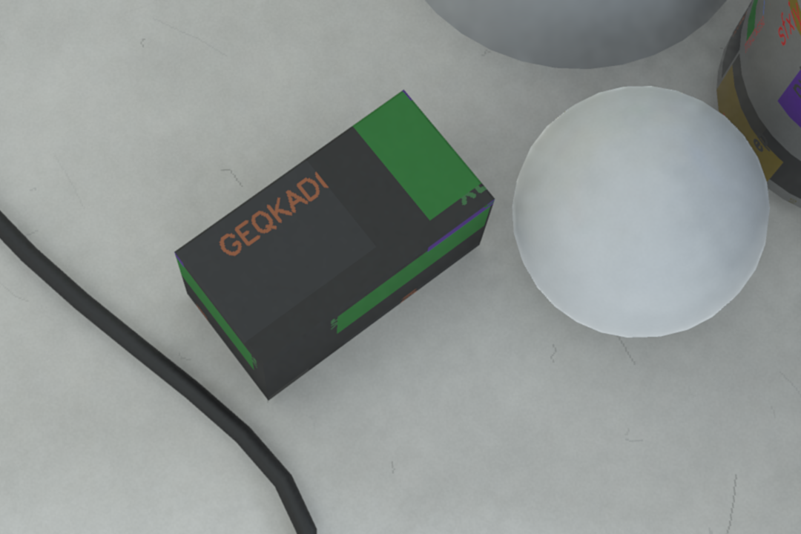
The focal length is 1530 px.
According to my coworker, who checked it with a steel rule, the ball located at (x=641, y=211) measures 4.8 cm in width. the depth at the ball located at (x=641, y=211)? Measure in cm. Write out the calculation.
Real size: about 4.8 cm (given)
Opposite edges: (523, 165), (758, 259)
Size in the image = sqrt((758 - 523)^2 + (259 - 165)^2) = 253 px
Distance = focal length * real size / size in the image = 1530 * 4.8 / 253 = 29.0 cm
